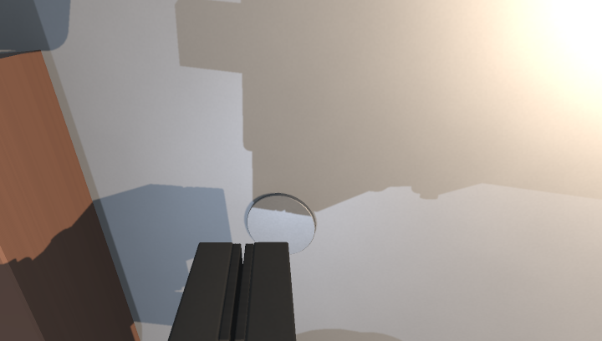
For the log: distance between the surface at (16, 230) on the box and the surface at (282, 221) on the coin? 77 mm.
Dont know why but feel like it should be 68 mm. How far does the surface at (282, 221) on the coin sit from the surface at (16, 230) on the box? 77 mm.
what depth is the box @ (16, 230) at 112 mm.
